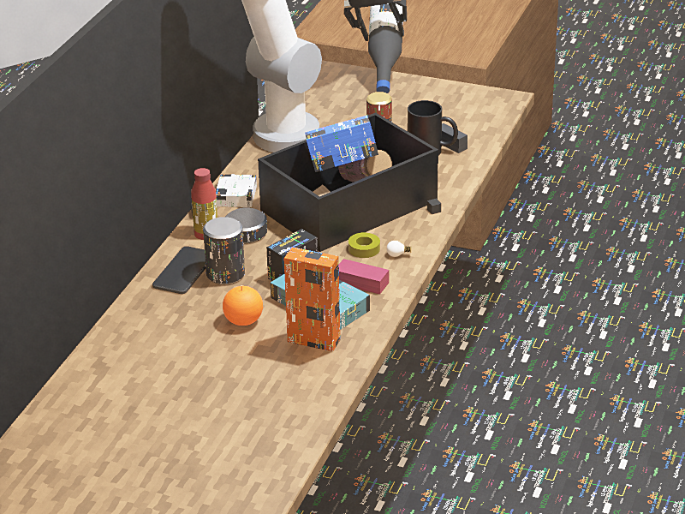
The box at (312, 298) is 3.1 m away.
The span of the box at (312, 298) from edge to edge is 0.1 m.
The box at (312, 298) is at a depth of 3.1 m.
